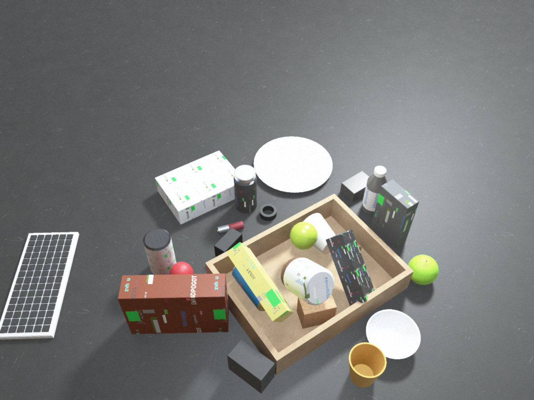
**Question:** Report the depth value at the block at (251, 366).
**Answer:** Roughly 111.4 cm

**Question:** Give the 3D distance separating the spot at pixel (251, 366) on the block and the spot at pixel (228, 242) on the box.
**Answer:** Roughly 34.7 cm

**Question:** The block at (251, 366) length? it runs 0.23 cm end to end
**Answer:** That 0.23 cm doesn't fit this picture. I'd estimate 10.5 cm.

